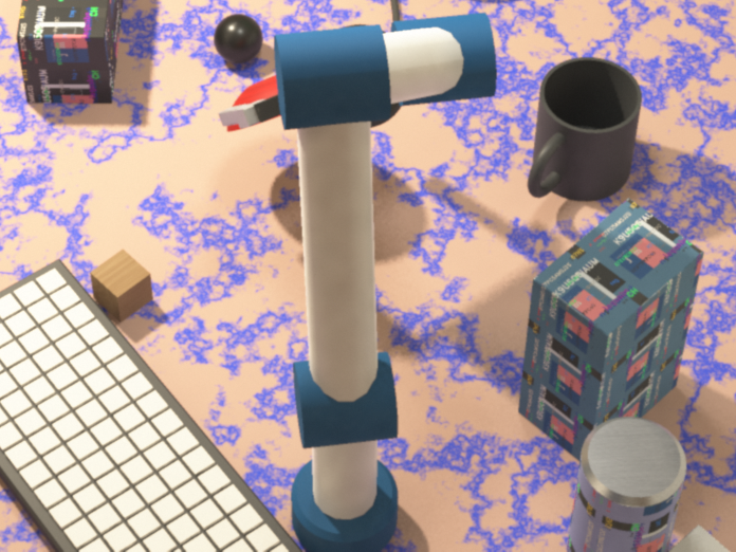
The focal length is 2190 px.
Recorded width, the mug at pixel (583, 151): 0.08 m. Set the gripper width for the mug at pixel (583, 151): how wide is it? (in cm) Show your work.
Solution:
Physical size = 8.0 cm (as stated)
So the width is 8.0 cm.
